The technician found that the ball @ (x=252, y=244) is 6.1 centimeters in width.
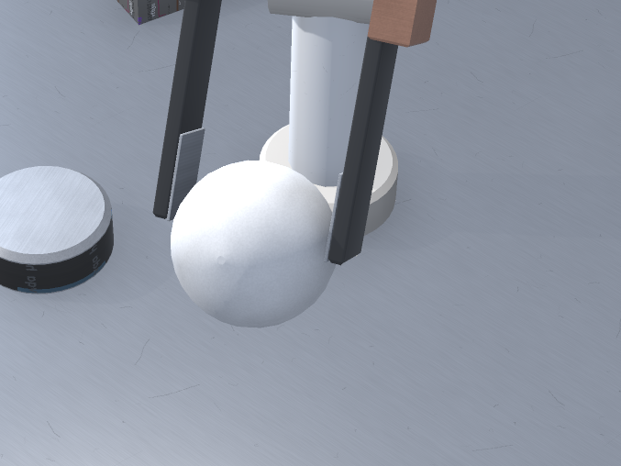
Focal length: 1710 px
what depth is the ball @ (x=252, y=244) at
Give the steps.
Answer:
Actual size = 6.1 cm, as given
Endpoints: (170, 249), (327, 239)
Apparent size = √((327 − 170)² + (249 − 239)²) = 157 px
Distance from the camera = focal length × actual size / apparent size = 1710 × 6.1 / 157 = 66.4 cm
